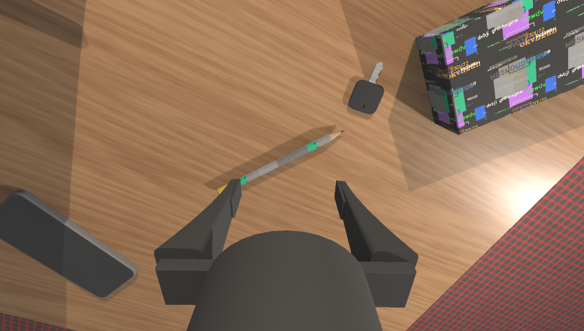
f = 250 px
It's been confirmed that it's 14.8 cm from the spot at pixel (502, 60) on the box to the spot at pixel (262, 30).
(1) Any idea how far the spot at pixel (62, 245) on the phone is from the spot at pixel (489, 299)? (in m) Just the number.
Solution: 1.721
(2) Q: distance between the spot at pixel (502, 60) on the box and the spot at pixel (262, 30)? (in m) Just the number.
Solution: 0.148
